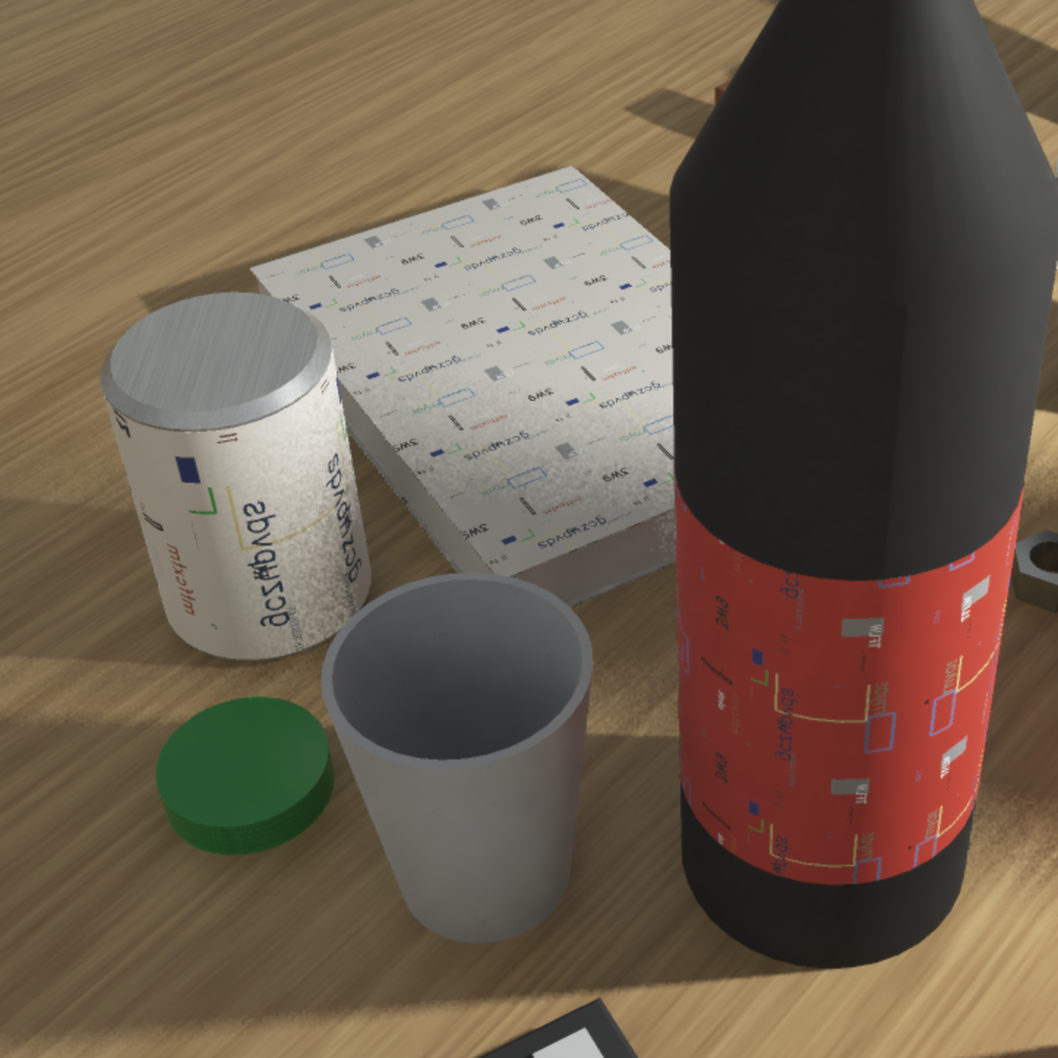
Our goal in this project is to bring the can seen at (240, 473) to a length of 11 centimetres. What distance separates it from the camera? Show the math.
True span ≈ 12.6 cm
Edges: (197, 297), (297, 652)
Span in the image = √((297 - 197)² + (652 - 297)²) = 369 px
Focal length ≈ 1740 px
Distance from the camera = focal length × true span / span in the image = 1740 × 12.6 / 369 = 59.4 cm
